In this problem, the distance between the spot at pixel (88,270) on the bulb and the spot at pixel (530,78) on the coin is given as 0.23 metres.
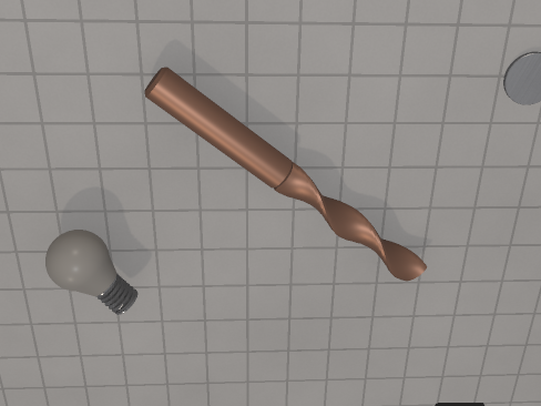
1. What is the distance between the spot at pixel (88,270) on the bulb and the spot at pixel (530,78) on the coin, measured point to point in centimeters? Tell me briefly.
23 centimeters
